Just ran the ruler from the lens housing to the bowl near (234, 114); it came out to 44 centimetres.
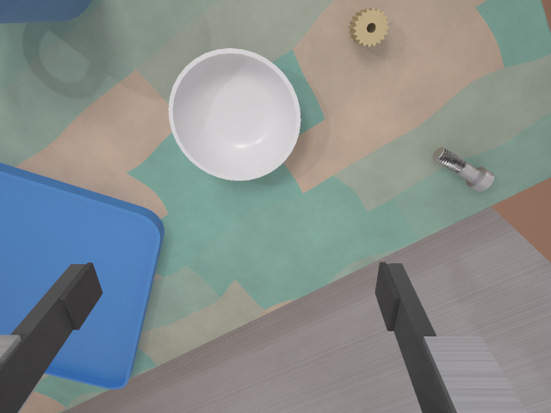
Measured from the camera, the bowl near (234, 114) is 44 centimetres away.
